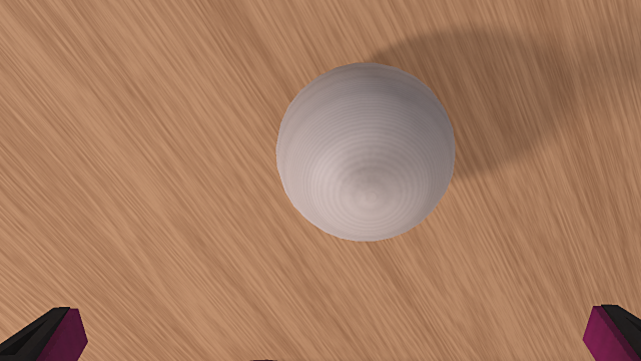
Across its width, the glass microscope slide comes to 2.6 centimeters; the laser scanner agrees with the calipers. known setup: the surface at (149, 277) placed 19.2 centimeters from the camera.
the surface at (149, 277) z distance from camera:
19.2 centimeters.
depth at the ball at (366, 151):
11.4 centimeters.
